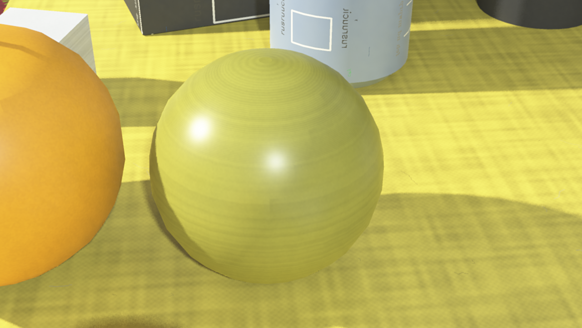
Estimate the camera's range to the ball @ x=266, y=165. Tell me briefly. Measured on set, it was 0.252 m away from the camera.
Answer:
According to the information above, 0.252 m.
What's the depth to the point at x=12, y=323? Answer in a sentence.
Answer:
The camera is 0.288 m from the point at x=12, y=323.
